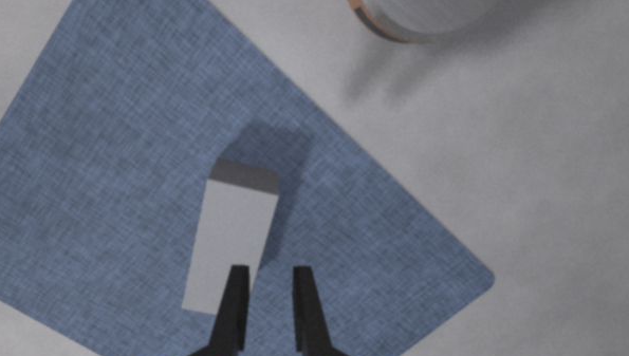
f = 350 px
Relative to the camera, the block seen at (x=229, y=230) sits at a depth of 19.8 cm.
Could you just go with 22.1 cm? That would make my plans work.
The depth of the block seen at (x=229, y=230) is 19.8 cm.
